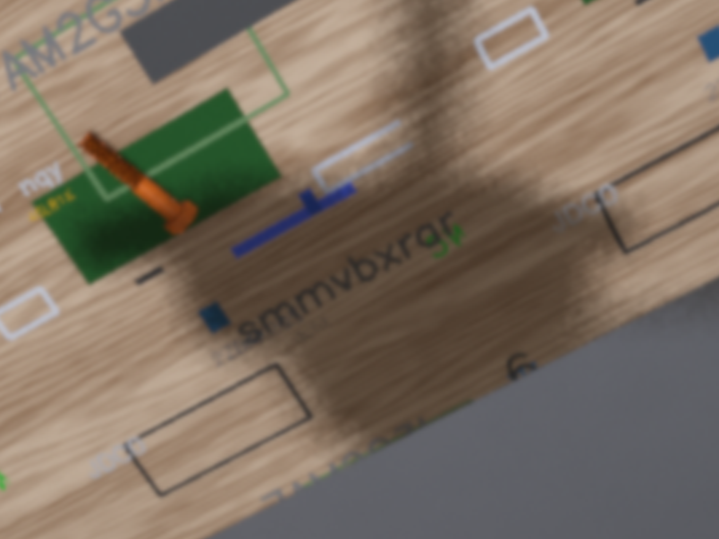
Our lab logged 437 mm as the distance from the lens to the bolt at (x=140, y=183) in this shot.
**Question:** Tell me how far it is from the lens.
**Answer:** 437 mm

